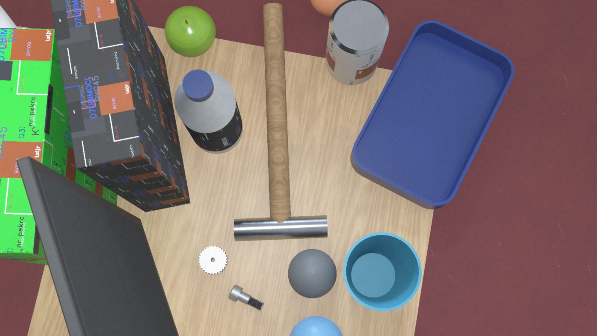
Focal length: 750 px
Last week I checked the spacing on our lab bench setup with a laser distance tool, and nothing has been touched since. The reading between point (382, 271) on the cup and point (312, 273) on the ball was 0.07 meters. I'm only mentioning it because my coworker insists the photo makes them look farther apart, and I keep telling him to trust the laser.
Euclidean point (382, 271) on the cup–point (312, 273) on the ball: 0.07 meters
